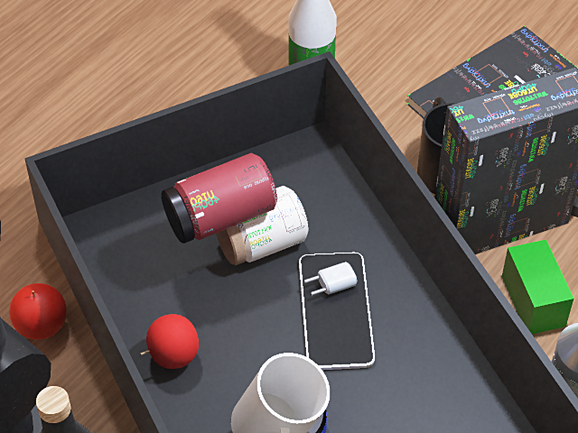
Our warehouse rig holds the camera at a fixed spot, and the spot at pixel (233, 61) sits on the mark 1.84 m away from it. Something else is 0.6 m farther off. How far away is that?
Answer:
2.44 m
